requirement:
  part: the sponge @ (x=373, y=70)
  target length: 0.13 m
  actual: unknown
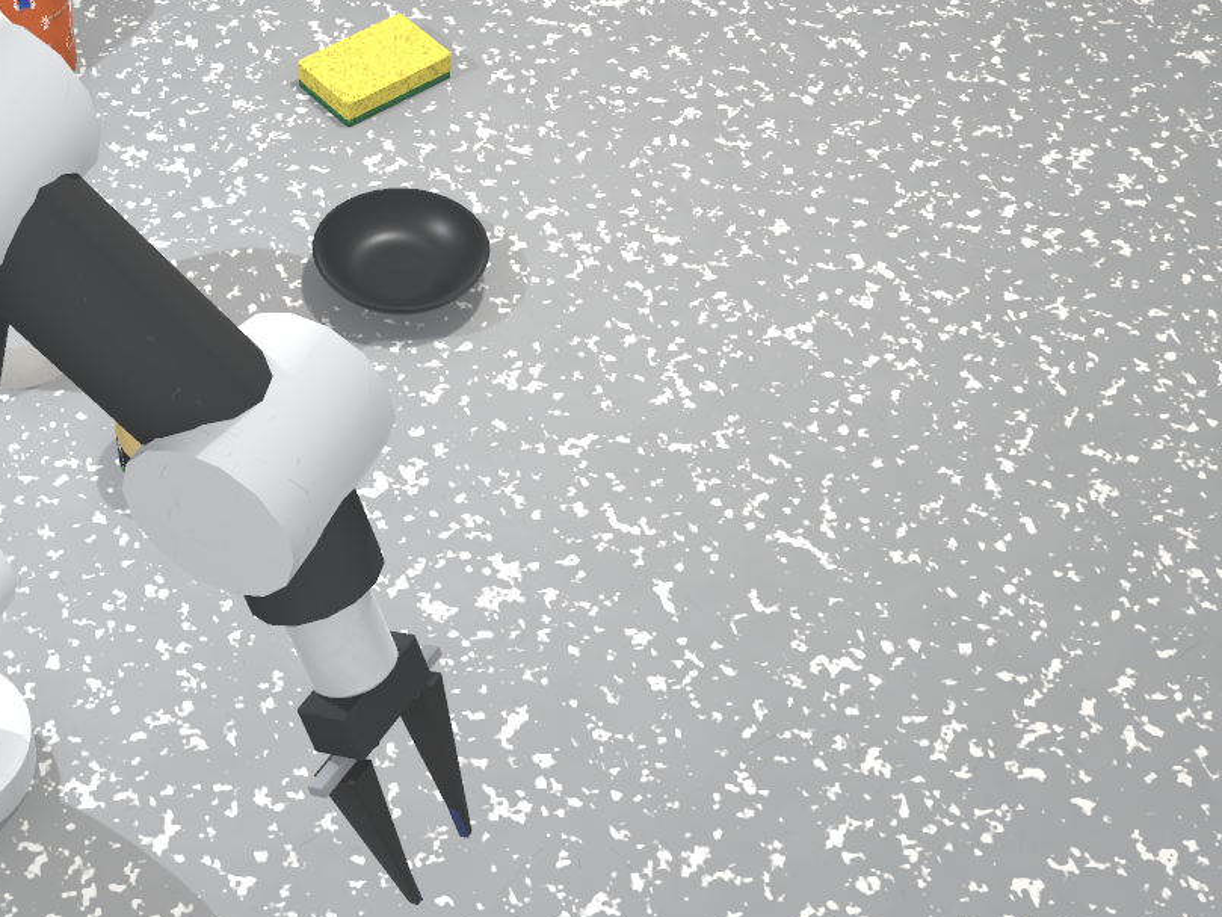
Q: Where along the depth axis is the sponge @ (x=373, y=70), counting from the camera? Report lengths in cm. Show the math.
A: True size: about 10.7 cm
Opposite edges: (315, 98), (435, 41)
Size in pixels = sqrt((435 - 315)^2 + (98 - 41)^2) = 133 px
Focal length: about 2170 px
Depth = focal length * true size / size in pixels = 2170 * 10.7 / 133 = 174.6 cm
